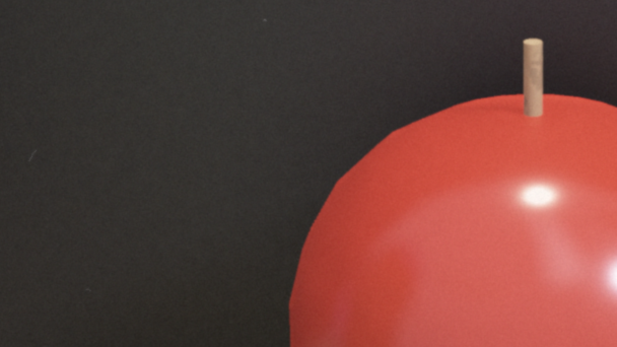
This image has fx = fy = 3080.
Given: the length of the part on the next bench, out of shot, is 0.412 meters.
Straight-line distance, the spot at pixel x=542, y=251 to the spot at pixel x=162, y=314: 0.093 meters.
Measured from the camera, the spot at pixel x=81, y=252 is 0.468 meters away.
